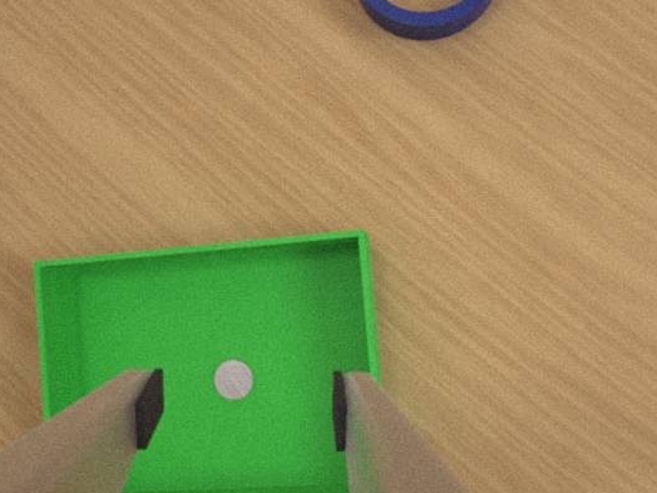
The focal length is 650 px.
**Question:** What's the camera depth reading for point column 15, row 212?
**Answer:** The camera is 0.44 m from point column 15, row 212.

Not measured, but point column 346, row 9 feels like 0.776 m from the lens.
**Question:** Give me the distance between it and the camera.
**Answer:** Close to 0.416 m.

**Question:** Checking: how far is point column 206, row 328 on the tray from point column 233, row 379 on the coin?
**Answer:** Estimated: 0.037 m.

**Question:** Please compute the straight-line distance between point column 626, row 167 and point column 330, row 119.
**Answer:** That's roughly 0.18 m.

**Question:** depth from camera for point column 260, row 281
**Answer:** Close to 0.412 m.

